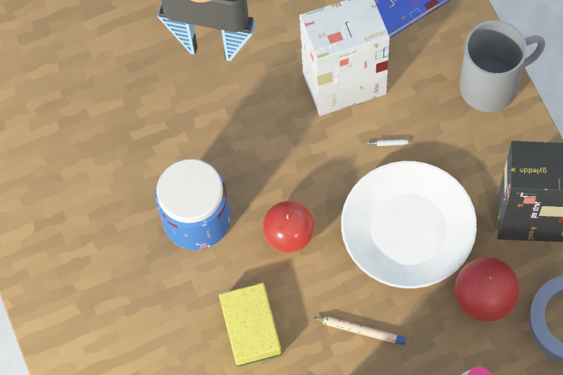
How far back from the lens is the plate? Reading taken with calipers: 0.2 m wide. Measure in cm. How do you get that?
Real size ~ 20.0 cm (from the question)
Endpoints: (341, 224), (476, 224)
Size in pixels = 476 - 341 = 135 px
Focal length ~ 1540 px
Distance from the camera = focal length * real size / size in pixels = 1540 * 20.0 / 135 = 228.1 cm
